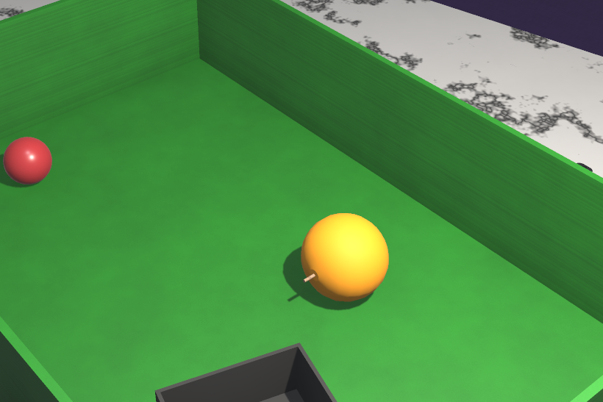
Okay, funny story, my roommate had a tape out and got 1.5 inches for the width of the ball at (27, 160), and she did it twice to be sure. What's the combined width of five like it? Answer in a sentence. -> That would be 7.5 inches.
